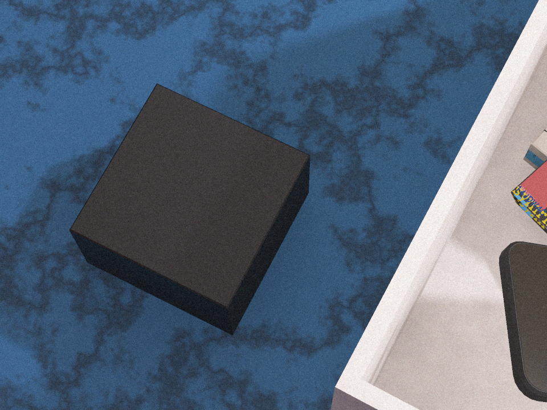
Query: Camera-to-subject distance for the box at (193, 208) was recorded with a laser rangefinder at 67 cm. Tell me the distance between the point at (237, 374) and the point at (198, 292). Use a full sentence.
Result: The distance from the point at (237, 374) to the point at (198, 292) is 7.5 cm.
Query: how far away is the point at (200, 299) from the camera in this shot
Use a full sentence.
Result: The distance from the camera to the point at (200, 299) is 66.3 cm.
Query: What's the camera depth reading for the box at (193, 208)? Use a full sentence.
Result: The box at (193, 208) has a depth from the camera of 67 cm.
